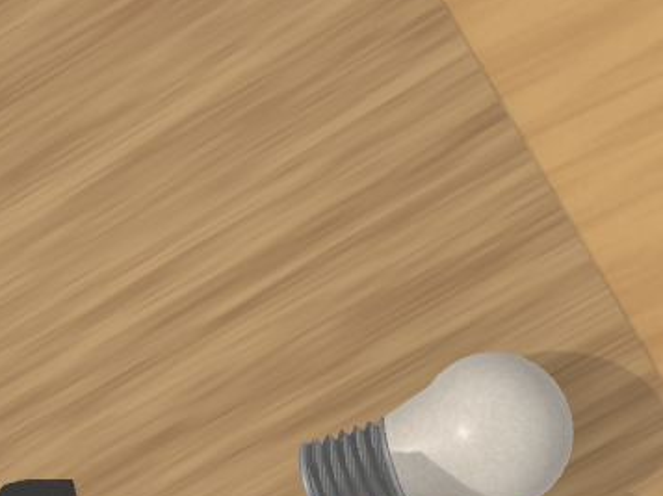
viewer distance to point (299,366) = 7 inches.
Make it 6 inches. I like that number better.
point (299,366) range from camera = 7 inches.
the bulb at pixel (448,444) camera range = 6 inches.
